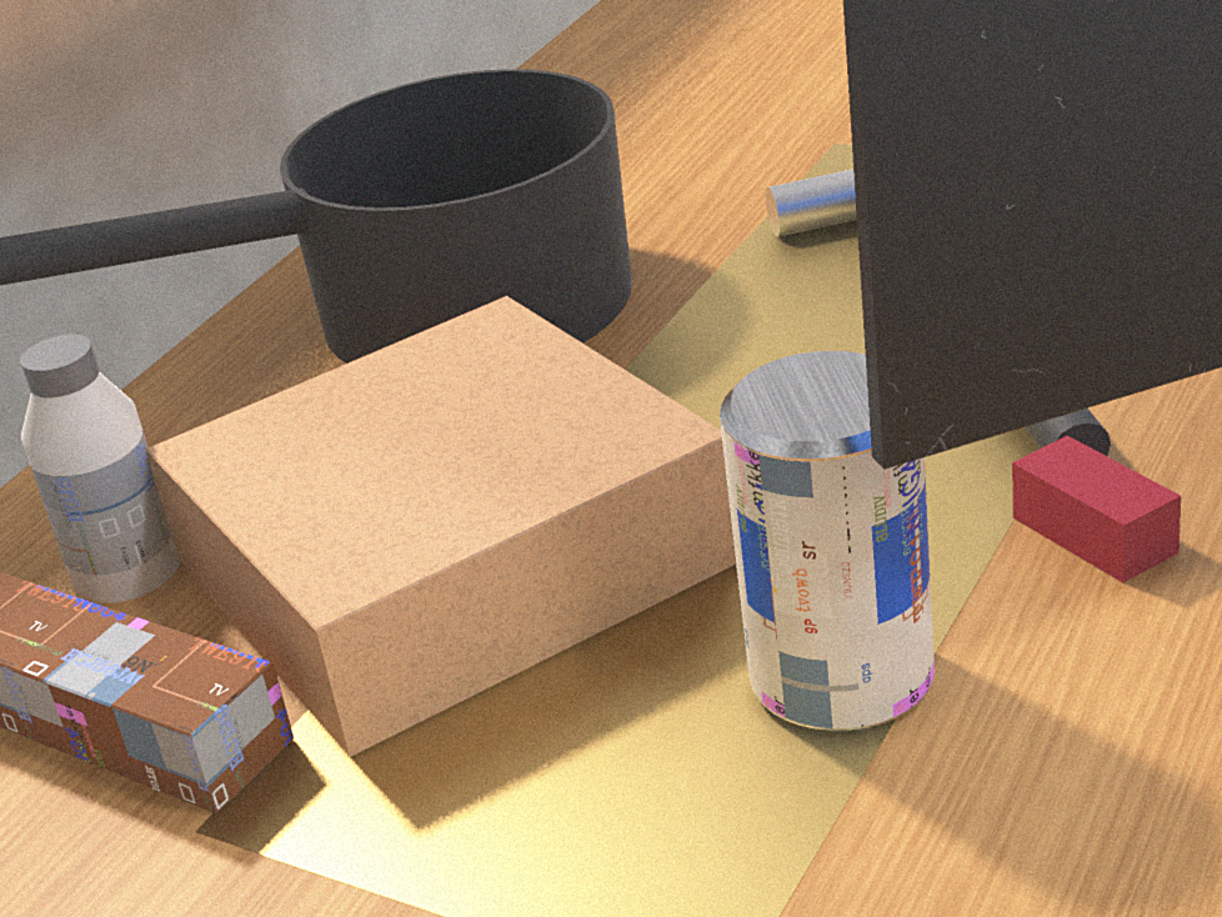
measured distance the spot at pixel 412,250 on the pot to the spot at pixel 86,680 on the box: 29 cm
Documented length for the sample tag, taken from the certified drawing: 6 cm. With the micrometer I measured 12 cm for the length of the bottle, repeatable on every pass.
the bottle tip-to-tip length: 12 cm
